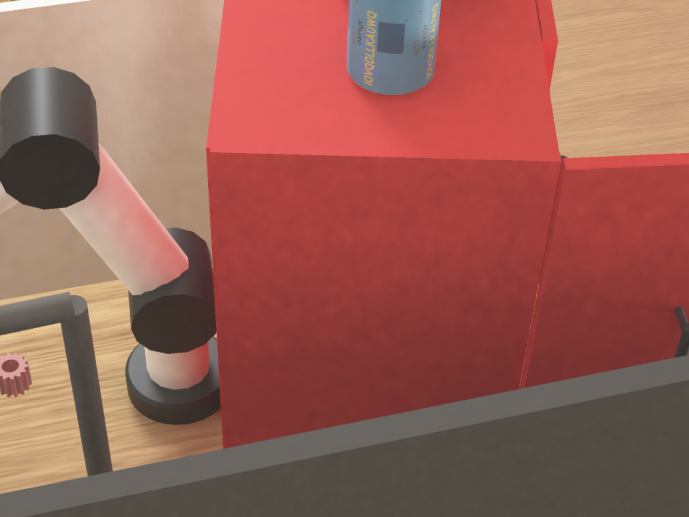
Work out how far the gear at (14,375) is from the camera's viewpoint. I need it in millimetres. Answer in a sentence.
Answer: The z-distance from the camera to the gear at (14,375) is 1123 millimeters.
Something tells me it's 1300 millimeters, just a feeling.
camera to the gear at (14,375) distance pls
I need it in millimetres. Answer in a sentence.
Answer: The camera is separated from the gear at (14,375) by 1123 millimeters.
